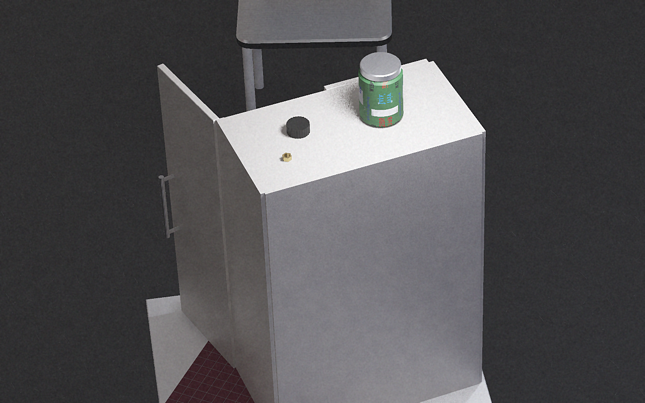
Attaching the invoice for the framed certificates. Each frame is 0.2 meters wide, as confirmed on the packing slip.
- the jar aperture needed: 0.08 meters
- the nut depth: 4.23 meters
